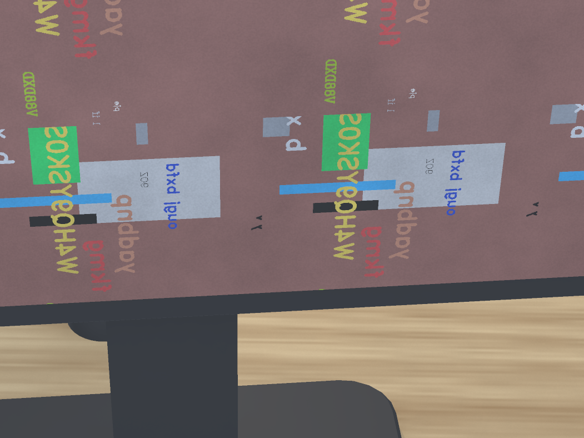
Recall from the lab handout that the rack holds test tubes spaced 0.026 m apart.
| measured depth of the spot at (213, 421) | 0.717 m |
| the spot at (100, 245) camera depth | 0.637 m |
